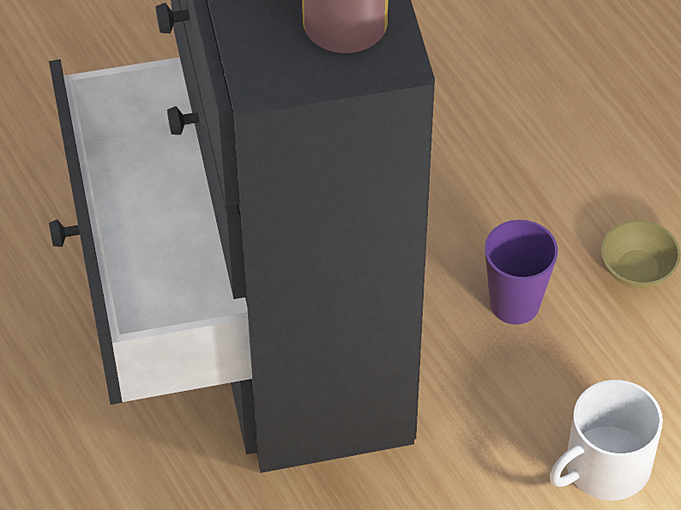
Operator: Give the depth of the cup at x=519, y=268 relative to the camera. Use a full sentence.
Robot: The distance from the camera to the cup at x=519, y=268 is 2.37 m.
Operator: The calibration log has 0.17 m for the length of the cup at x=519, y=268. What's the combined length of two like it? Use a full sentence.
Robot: That would be 0.34 m.
